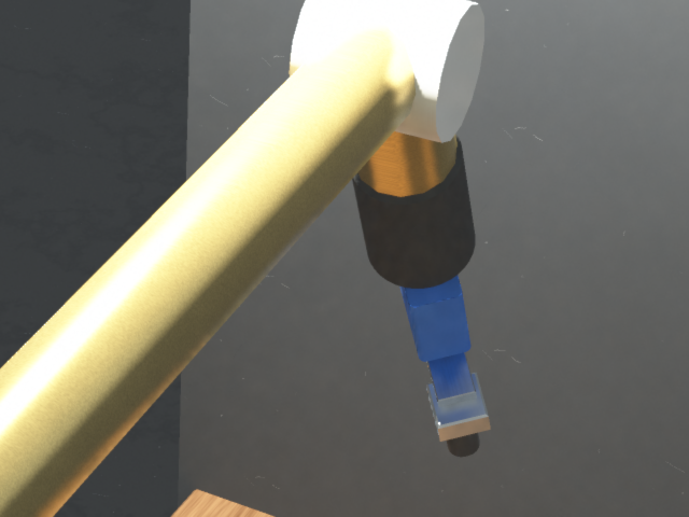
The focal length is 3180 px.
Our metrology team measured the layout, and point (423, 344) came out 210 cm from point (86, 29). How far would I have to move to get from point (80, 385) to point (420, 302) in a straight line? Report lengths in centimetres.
Around 39.6 cm.
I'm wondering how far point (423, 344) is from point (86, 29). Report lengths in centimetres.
210 cm.
